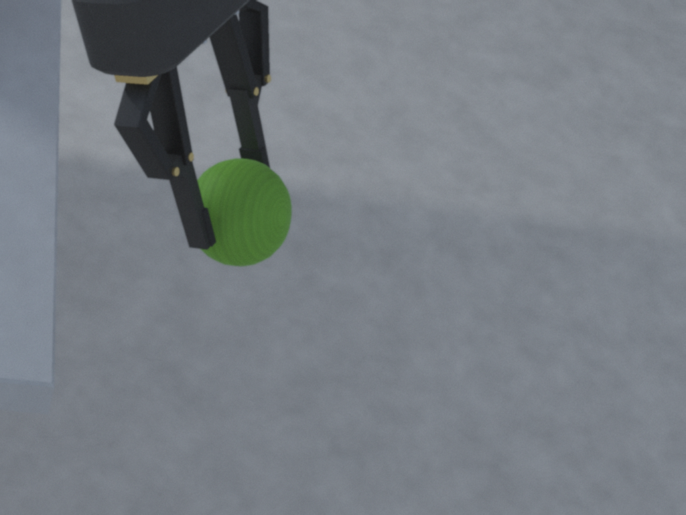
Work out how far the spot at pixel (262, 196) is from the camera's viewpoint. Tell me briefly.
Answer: It's 83 centimetres away.
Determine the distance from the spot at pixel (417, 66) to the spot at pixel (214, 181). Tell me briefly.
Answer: They're about 175.2 centimetres apart.
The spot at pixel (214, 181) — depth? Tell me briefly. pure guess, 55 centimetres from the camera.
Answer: That's 83.2 centimetres.
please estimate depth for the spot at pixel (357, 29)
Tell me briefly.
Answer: 258.2 centimetres or so.
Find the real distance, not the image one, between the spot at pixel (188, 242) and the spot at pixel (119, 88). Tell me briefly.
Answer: That's roughly 149.7 centimetres.
